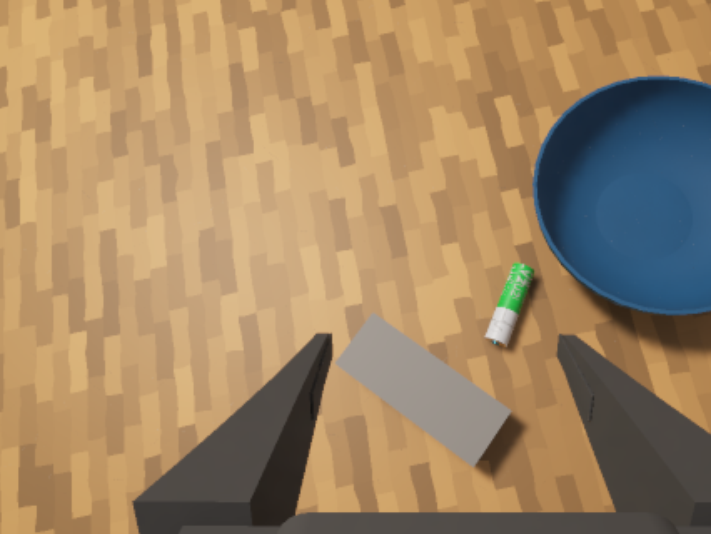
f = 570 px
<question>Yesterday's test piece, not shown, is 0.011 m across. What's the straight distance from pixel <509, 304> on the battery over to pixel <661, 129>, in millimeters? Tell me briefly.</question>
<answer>Around 195 mm.</answer>
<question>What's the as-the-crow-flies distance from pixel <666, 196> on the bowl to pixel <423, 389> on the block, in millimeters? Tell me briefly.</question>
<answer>Around 255 mm, point to point.</answer>
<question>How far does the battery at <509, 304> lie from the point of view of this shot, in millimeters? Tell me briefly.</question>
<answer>Depth: 430 mm.</answer>
